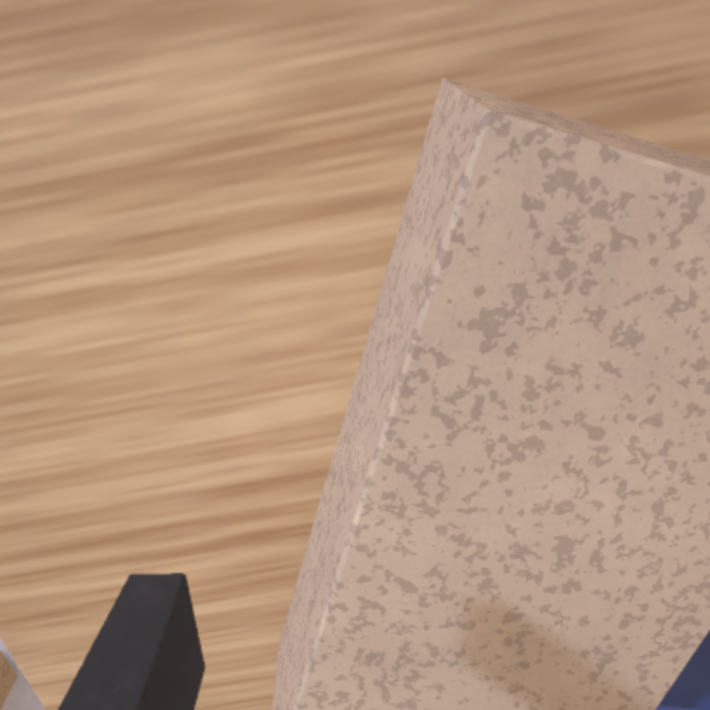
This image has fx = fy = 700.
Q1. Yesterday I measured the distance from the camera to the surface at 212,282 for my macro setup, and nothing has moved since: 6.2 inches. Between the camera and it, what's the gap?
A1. 6.2 inches.

